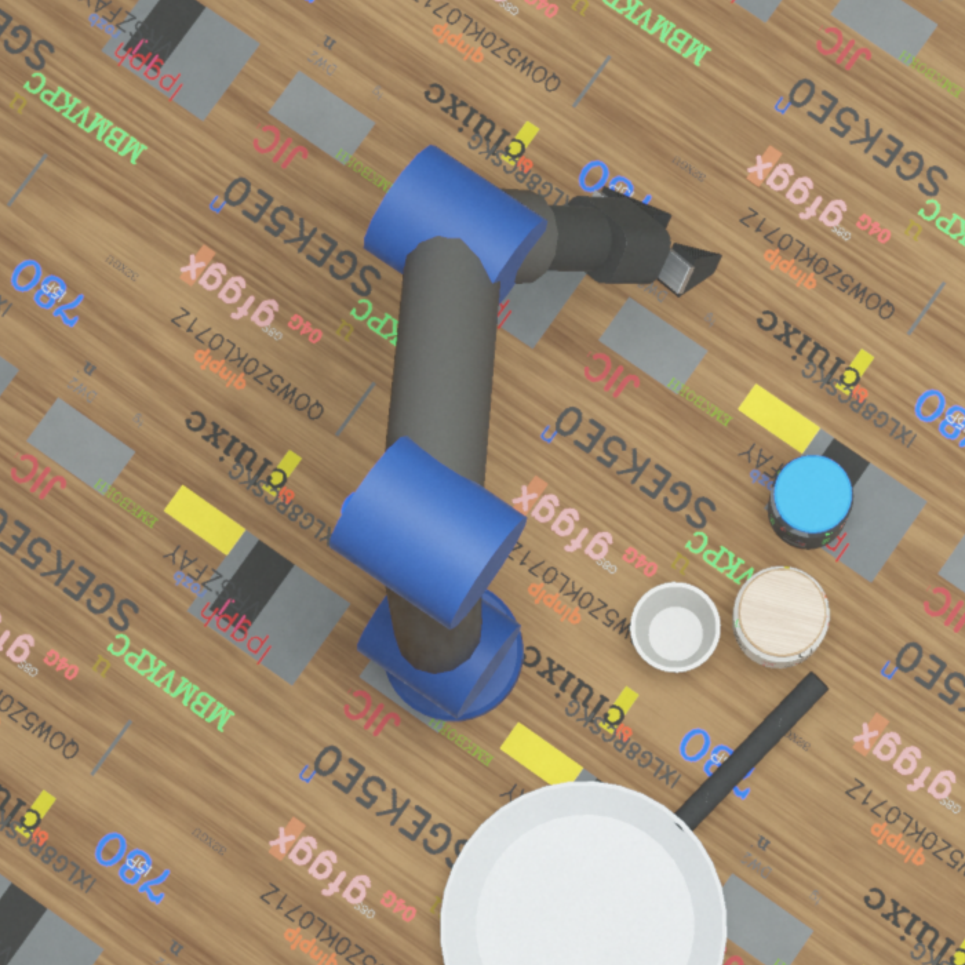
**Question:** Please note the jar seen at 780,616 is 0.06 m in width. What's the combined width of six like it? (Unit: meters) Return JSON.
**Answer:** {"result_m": 0.36}

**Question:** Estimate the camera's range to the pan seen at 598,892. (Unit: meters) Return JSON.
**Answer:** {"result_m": 1.97}

